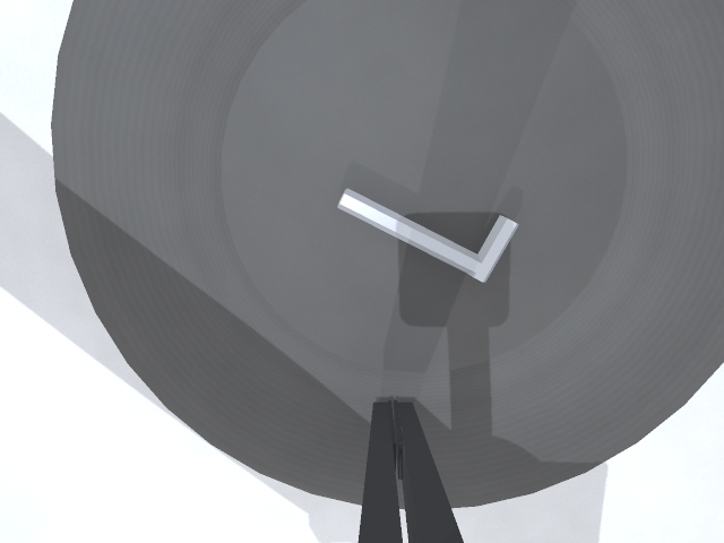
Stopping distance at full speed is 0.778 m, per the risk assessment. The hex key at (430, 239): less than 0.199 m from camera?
Yes
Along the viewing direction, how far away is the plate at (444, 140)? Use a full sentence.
Along the camera's viewing axis, the plate at (444, 140) is 0.168 m out.
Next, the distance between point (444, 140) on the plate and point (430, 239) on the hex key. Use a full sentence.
Between point (444, 140) on the plate and point (430, 239) on the hex key, the distance is 0.035 m.
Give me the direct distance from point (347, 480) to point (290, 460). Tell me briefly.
The straight-line distance between point (347, 480) and point (290, 460) is 0.024 m.
